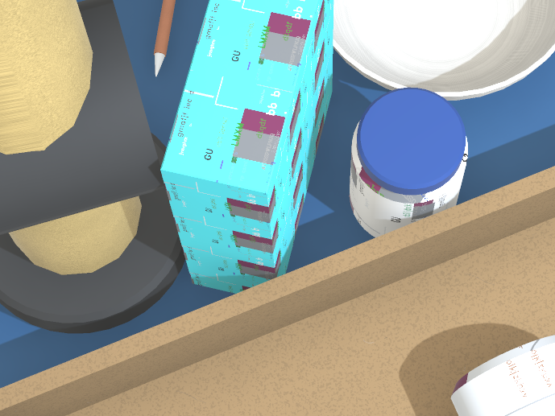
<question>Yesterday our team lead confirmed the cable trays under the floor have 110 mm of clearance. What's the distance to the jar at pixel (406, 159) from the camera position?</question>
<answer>About 932 mm.</answer>
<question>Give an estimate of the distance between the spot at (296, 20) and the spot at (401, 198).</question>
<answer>Approximately 151 mm.</answer>
